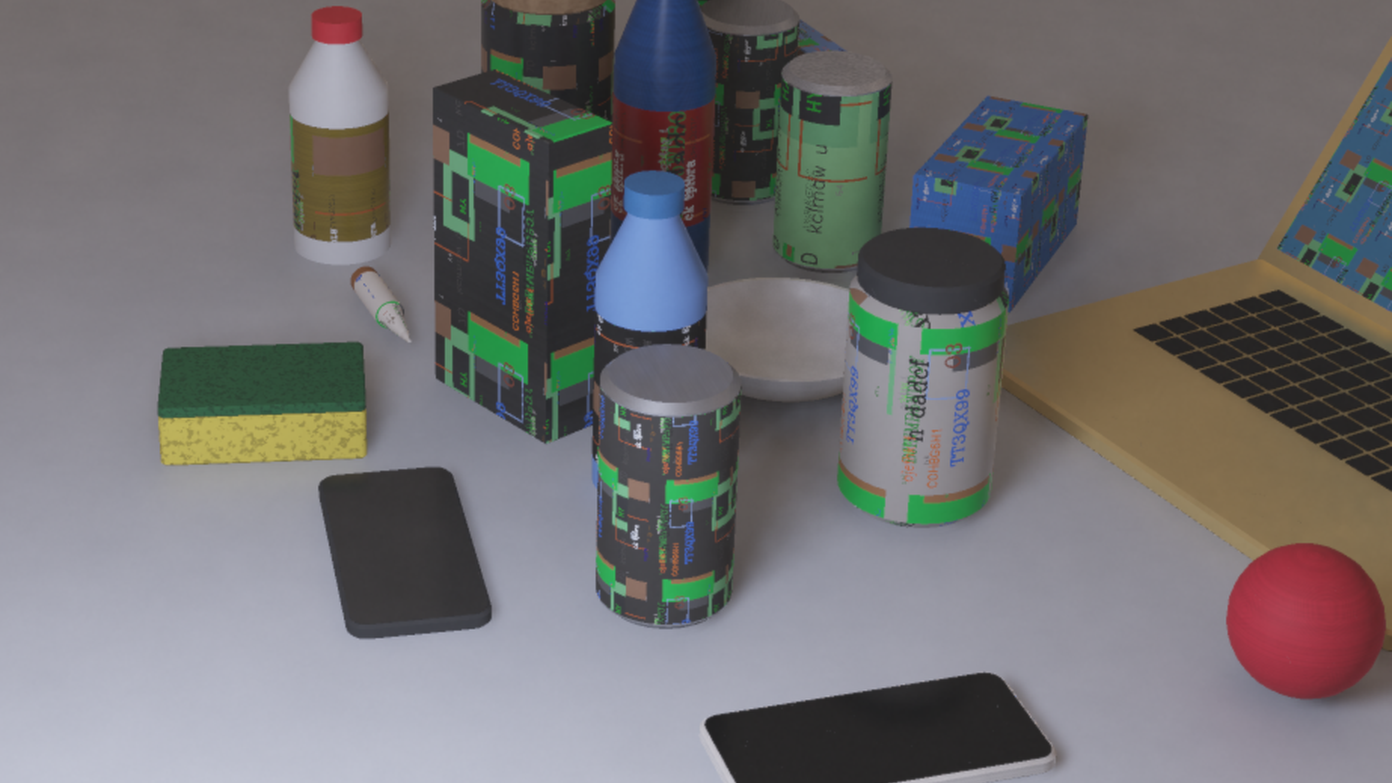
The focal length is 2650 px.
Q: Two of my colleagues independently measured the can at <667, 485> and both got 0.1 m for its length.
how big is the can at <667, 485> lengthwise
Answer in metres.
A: 0.1
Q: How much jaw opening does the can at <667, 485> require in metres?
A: 0.05
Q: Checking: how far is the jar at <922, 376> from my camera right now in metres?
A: 0.97
